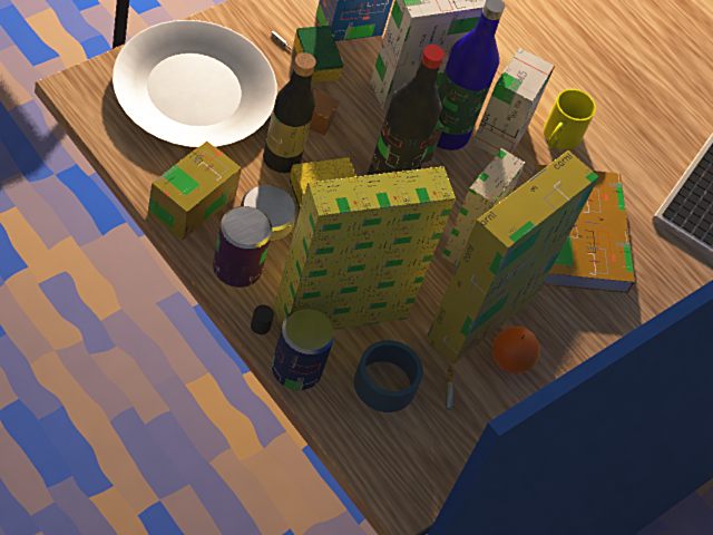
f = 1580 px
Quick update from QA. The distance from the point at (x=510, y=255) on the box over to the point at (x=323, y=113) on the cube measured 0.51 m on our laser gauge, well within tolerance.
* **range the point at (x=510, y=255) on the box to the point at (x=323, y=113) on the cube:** 0.51 m
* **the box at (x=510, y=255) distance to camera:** 2.13 m
